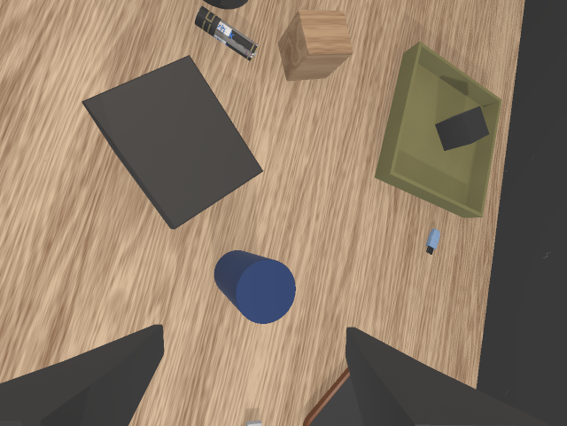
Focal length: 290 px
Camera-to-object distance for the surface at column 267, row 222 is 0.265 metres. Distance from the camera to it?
0.265 metres.
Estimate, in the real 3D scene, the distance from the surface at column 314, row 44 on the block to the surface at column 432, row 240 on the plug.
About 0.243 metres.
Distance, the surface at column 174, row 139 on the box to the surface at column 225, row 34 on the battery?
About 0.15 metres.
